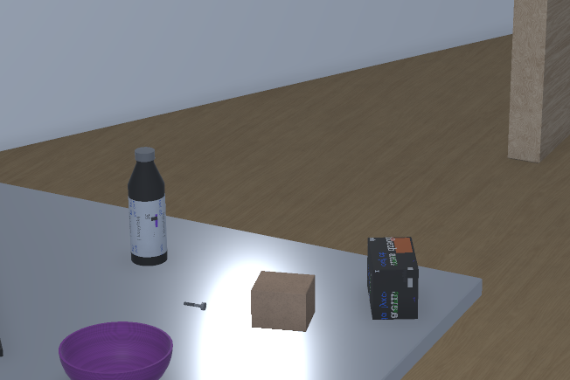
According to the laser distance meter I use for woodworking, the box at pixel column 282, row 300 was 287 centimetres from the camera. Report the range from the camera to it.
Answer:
287 centimetres
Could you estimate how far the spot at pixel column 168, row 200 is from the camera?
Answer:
560 centimetres
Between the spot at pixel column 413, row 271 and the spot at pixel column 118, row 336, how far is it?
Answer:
51 centimetres
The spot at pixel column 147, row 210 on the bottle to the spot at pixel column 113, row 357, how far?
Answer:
41 centimetres
